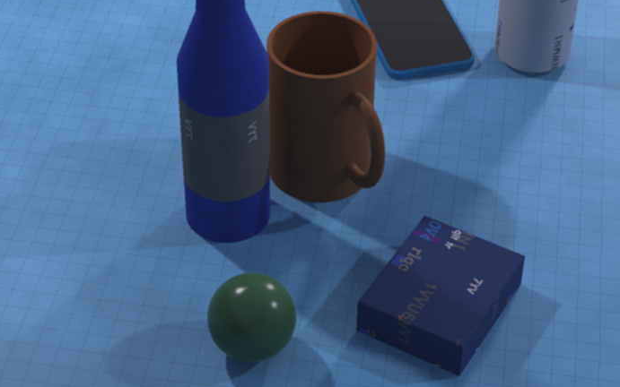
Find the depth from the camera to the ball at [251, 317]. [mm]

942 mm

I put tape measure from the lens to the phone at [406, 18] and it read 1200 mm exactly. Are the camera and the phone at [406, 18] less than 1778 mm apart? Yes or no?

yes

